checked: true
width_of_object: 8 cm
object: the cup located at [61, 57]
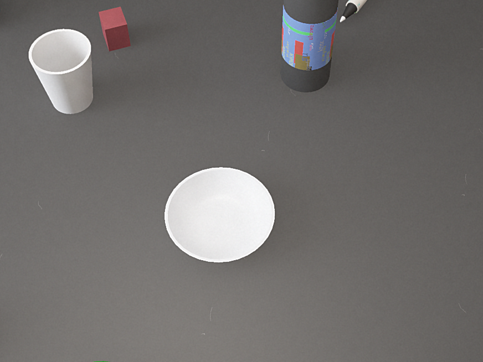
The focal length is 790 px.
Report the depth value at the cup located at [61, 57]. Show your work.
Physical size = 8.0 cm (your figure)
Edge pixels: (41, 83), (90, 58)
Size in the image = sqrt((90 - 41)**2 + (83 - 58)**2) = 55 px
Depth = focal length * physical size / size in the image = 790 * 8.0 / 55 = 114.9 cm
